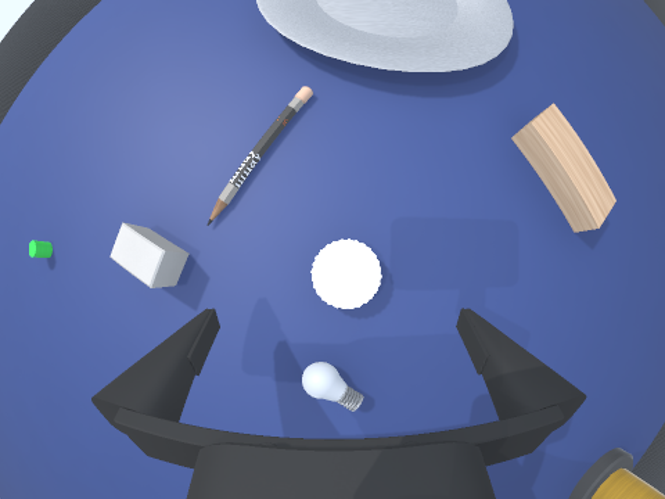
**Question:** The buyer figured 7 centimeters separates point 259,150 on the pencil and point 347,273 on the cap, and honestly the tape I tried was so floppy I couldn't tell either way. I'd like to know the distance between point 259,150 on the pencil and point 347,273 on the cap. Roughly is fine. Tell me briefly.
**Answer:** Roughly 9 centimeters in a straight line.

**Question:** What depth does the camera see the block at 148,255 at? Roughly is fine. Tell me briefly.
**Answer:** Around 14 centimeters.

